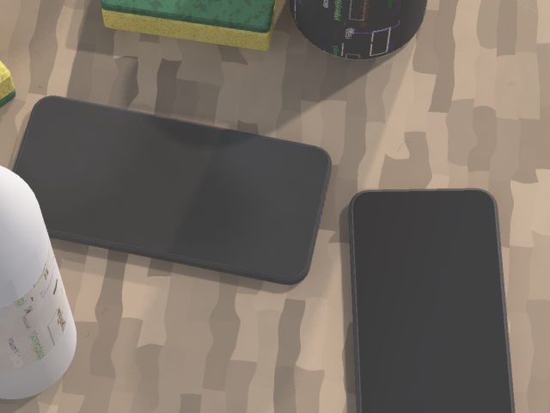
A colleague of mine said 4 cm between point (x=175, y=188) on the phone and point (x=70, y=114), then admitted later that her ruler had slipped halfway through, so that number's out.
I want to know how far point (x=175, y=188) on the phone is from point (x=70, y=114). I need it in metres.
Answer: 0.07 m
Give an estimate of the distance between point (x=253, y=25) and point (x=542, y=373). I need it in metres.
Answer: 0.232 m
